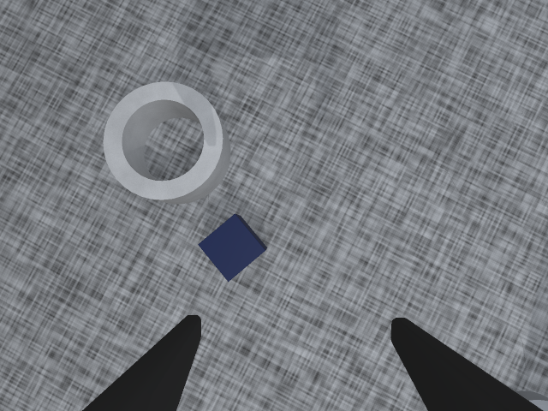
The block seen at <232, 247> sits 29.2 centimetres from the camera.
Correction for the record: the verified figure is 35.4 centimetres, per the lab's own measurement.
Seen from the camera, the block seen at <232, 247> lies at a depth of 35.4 centimetres.
